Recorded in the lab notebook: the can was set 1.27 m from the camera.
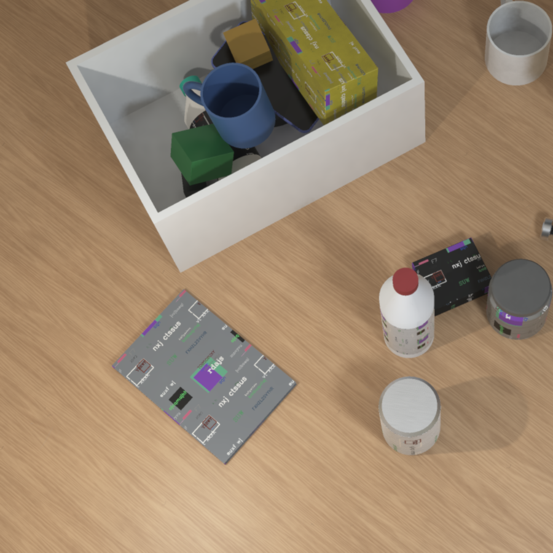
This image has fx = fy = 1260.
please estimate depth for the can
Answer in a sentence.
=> That's 1.27 m.
